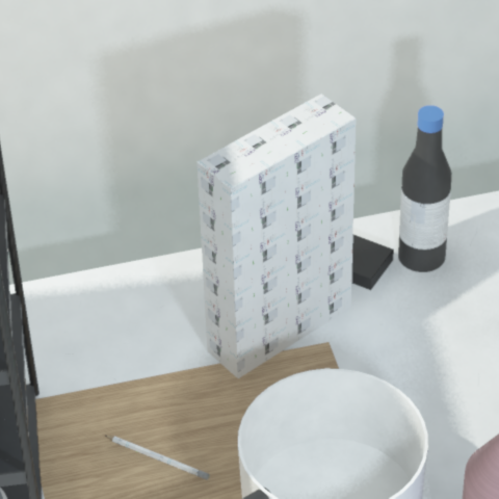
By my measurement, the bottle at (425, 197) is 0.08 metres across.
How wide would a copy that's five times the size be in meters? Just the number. 0.4
